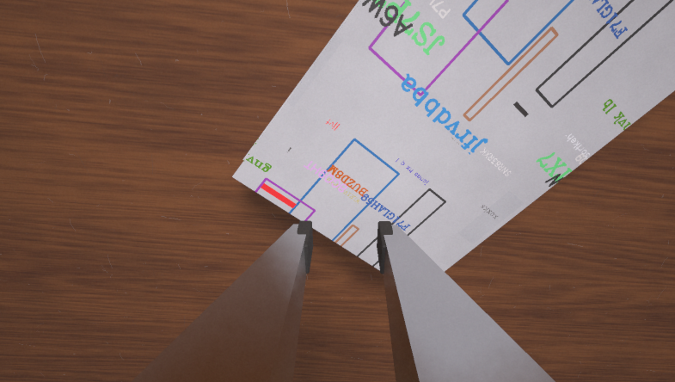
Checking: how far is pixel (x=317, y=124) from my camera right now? Depth: 168 mm.
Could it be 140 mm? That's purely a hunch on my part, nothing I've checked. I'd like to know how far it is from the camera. About 168 mm.
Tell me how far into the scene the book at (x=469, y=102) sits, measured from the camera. The depth is 163 mm.
